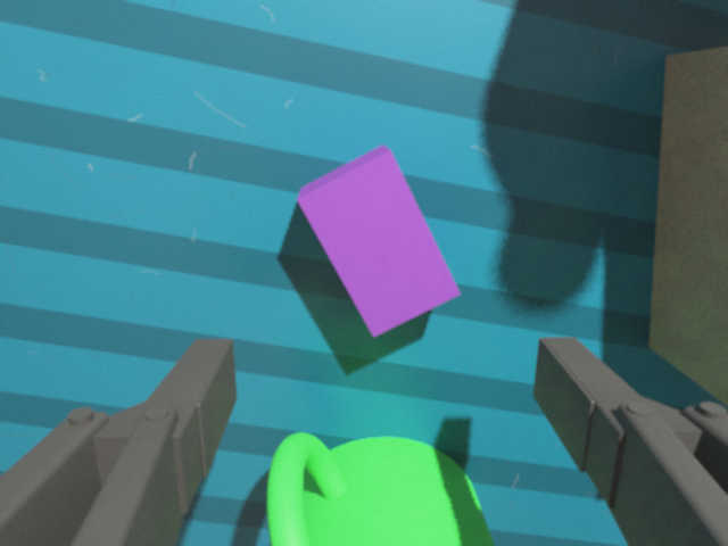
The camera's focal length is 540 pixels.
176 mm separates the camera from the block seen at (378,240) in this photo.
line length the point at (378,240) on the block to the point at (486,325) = 67 mm
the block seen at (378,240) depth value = 176 mm
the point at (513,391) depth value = 225 mm
